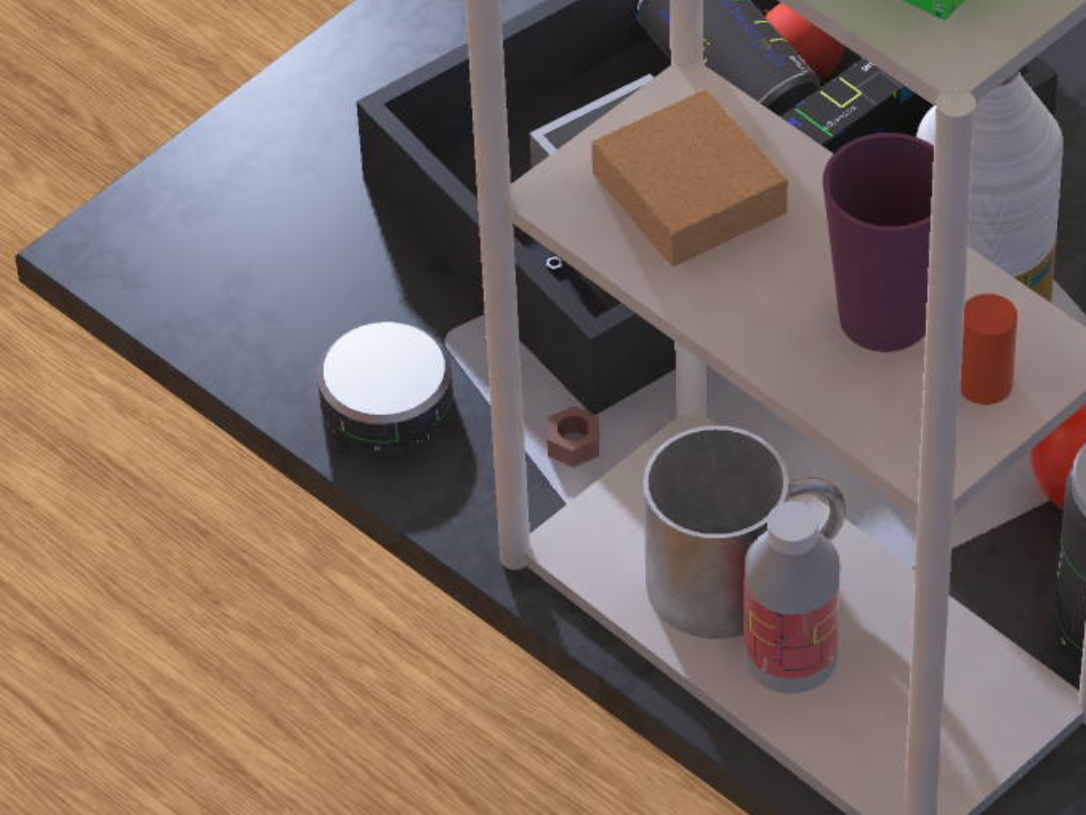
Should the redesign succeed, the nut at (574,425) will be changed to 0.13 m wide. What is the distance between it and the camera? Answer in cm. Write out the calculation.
Actual span ≈ 3.1 cm
Edge pixels: (548, 437), (598, 437)
Span in pixels = 598 - 548 = 50 px
Focal length ≈ 4680 px
Distance = focal length × actual span / span in pixels = 4680 × 3.1 / 50 = 290.2 cm
